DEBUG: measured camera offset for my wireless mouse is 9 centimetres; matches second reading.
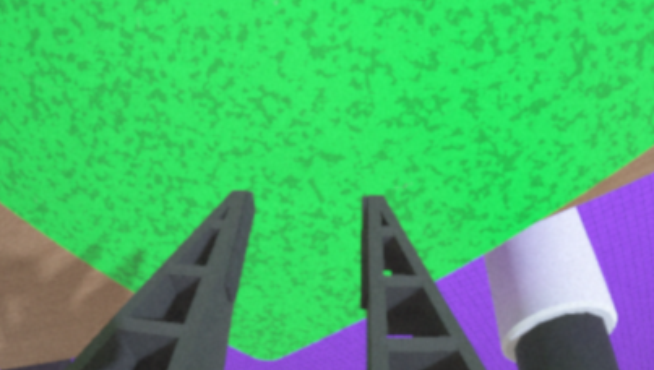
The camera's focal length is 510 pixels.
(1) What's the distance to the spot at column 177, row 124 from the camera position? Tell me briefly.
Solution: Roughly 25.3 centimetres from the viewpoint.
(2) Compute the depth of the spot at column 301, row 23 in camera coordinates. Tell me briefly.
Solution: Close to 21.2 centimetres.
